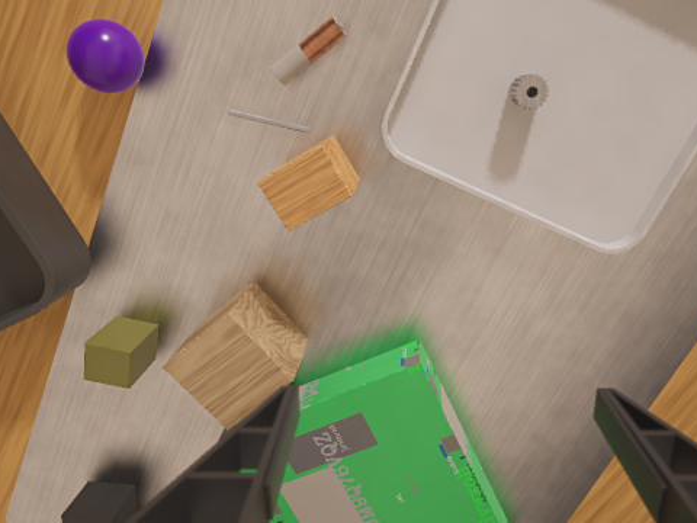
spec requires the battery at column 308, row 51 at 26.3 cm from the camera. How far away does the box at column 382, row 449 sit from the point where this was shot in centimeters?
41.4 cm

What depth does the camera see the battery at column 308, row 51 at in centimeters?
35.4 cm

